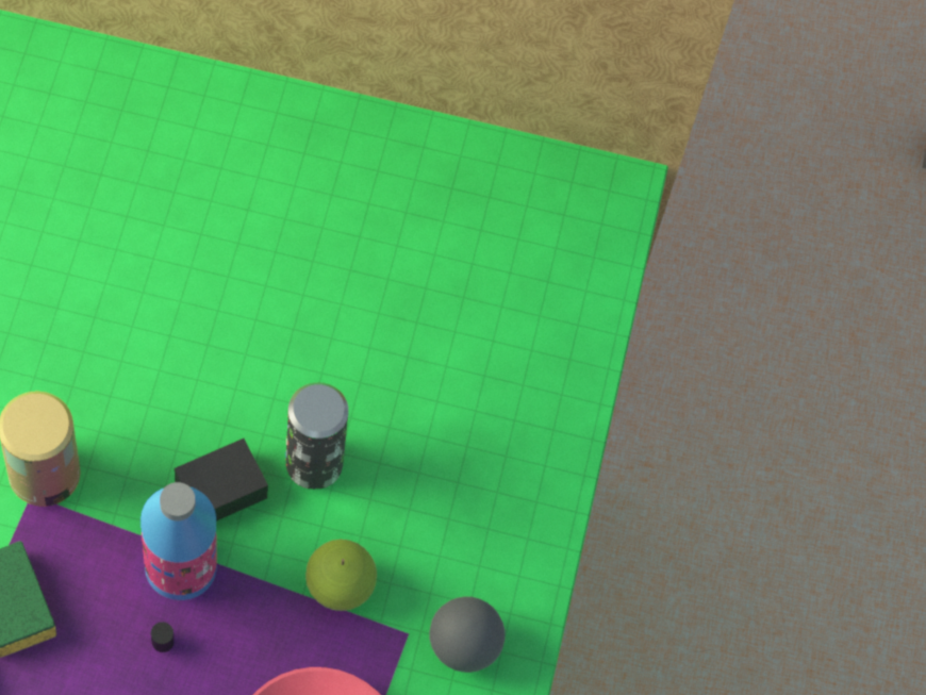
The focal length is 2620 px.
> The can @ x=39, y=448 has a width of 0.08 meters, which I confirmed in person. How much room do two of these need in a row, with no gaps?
0.16 meters
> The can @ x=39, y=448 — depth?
2.85 meters
